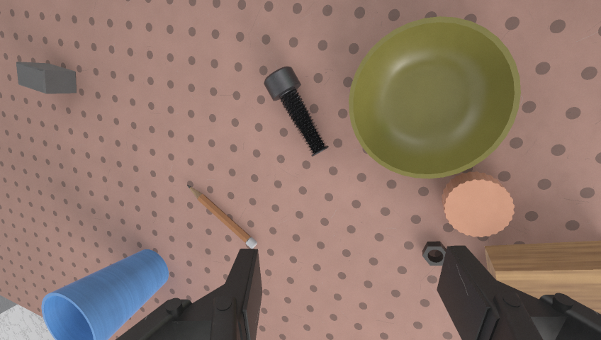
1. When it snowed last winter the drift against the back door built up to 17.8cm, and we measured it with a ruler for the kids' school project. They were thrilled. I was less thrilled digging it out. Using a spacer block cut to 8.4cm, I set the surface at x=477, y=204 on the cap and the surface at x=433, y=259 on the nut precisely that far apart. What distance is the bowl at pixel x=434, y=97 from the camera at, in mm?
The camera is 289mm from the bowl at pixel x=434, y=97.
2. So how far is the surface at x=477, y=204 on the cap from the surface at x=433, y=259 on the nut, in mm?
From what you told me, 84mm.
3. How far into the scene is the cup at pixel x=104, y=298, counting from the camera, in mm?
Depth: 385mm.
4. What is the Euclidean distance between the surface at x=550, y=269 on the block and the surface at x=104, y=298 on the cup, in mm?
483mm
